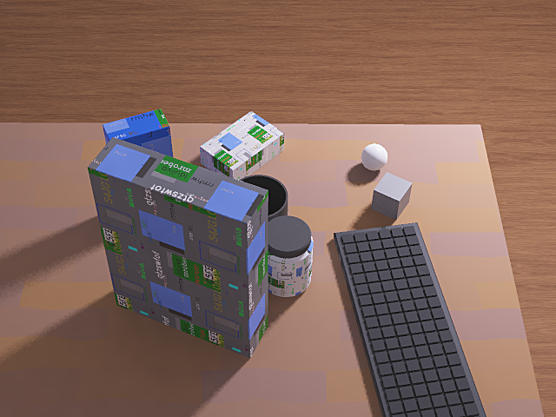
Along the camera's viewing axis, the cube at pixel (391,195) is 137.9 cm out.
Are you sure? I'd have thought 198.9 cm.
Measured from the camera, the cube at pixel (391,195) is 137.9 cm away.
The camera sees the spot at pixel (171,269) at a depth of 116.3 cm.
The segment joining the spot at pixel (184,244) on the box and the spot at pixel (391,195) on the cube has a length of 39.7 cm.
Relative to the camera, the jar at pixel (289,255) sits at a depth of 123.3 cm.
